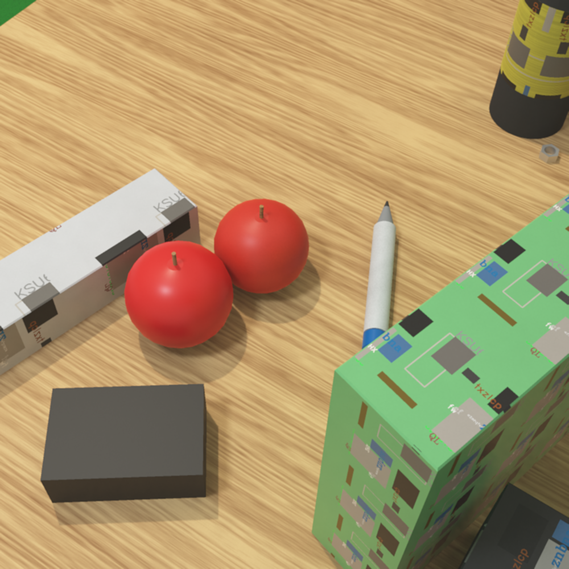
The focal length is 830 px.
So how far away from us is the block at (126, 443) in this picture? roughly 454 mm
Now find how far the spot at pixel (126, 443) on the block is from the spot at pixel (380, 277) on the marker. roughly 197 mm
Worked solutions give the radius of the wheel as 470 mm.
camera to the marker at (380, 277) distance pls roughly 545 mm
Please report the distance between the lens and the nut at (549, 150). roughly 637 mm
